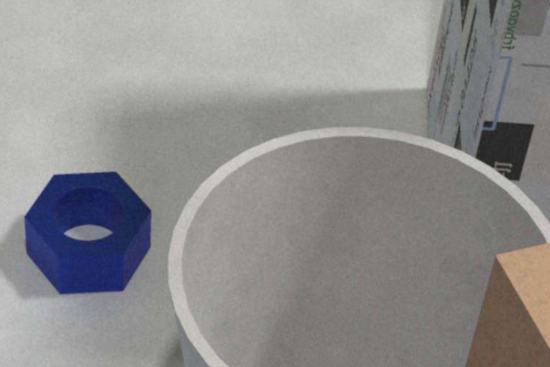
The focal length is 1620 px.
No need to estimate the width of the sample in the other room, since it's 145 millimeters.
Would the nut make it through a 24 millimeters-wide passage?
Nope
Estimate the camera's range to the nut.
Roughly 482 millimeters
